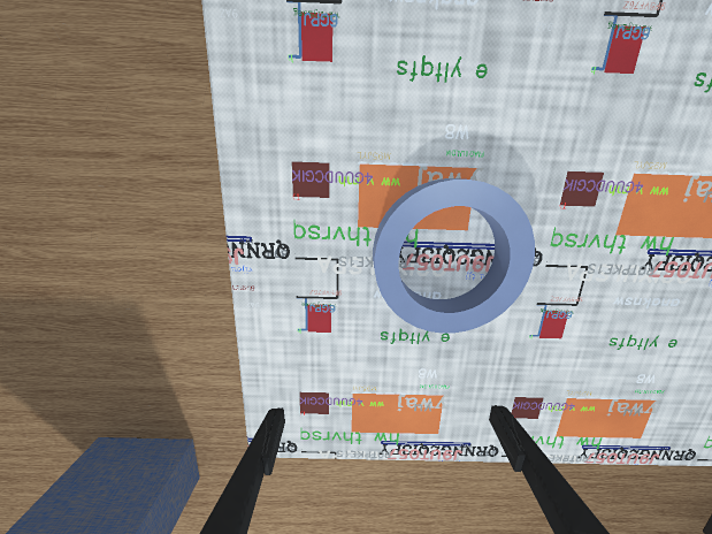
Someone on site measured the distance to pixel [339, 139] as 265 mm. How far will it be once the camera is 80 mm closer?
185 mm.
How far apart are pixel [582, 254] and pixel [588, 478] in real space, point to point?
Roughly 1794 mm.
